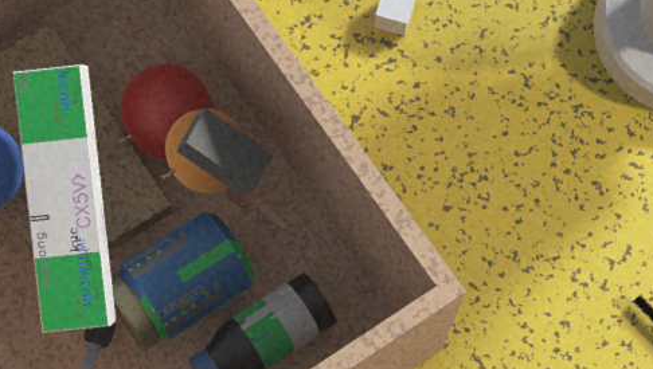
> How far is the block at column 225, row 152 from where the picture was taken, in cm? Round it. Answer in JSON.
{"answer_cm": 120}
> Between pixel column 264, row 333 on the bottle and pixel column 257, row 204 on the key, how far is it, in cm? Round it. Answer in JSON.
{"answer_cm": 12}
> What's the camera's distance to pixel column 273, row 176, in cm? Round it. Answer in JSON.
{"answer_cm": 133}
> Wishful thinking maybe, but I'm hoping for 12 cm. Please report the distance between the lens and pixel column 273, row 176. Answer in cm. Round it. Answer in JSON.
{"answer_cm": 133}
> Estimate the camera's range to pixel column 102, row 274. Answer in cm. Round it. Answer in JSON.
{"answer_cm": 119}
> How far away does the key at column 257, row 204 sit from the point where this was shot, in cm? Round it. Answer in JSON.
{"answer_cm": 131}
